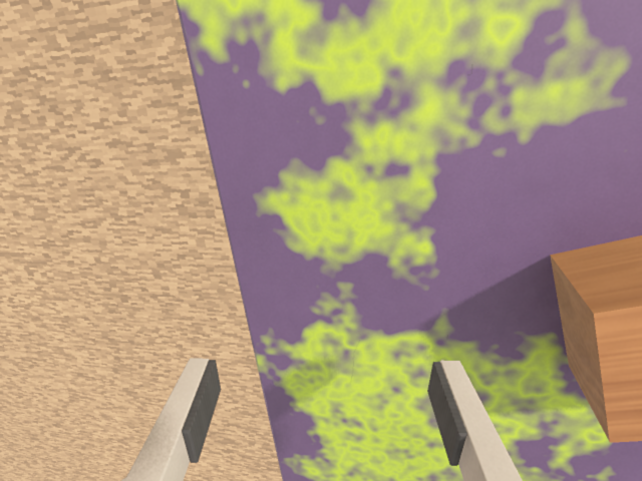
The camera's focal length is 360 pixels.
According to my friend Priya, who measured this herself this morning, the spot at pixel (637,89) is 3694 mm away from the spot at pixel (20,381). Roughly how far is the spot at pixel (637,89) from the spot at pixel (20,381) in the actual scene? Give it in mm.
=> 3694 mm
